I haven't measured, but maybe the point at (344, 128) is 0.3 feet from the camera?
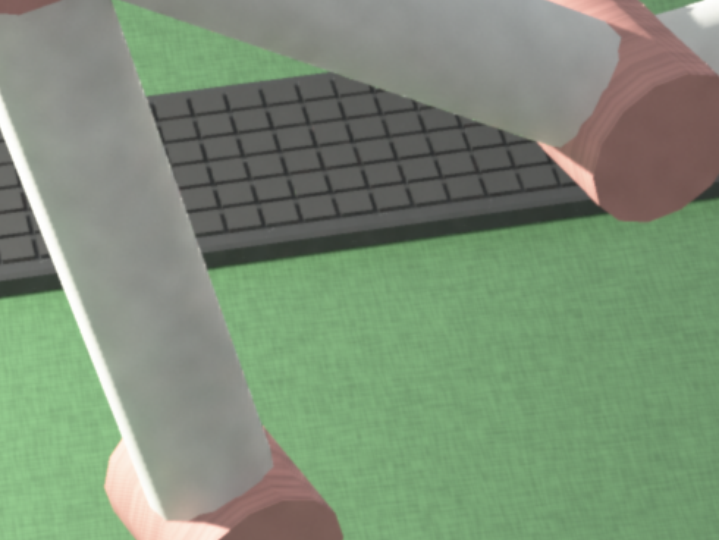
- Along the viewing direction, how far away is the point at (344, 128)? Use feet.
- About 6.8 feet
